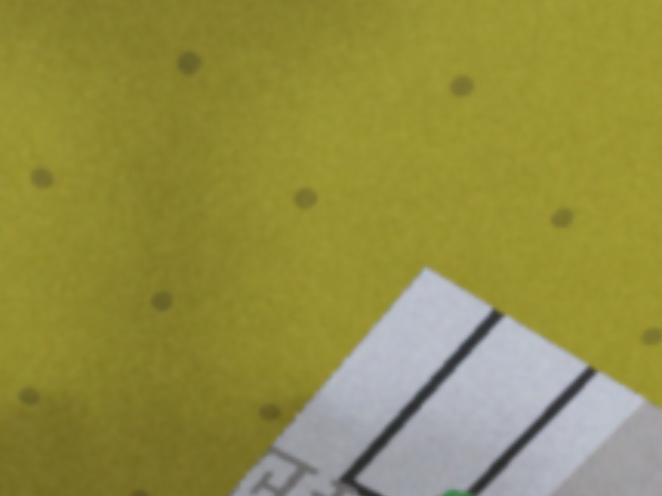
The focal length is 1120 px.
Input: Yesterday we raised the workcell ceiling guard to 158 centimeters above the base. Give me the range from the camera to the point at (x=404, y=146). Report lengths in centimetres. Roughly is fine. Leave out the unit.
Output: 12
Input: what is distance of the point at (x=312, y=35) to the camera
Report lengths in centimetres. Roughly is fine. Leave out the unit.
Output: 12
